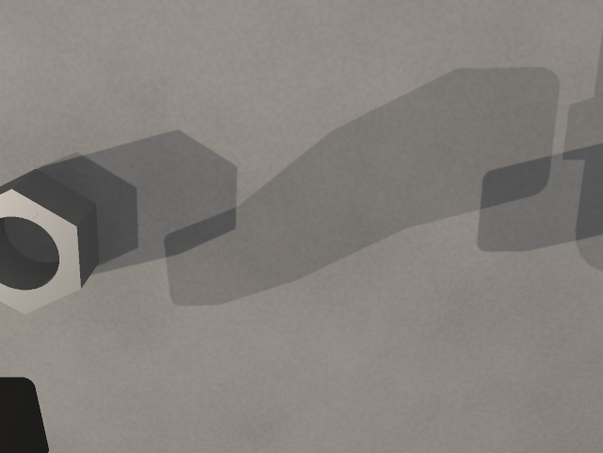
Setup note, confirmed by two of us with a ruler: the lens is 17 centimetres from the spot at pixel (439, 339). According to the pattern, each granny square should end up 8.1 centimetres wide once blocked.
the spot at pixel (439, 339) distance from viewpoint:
17 centimetres
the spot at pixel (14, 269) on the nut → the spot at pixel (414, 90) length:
9.5 centimetres
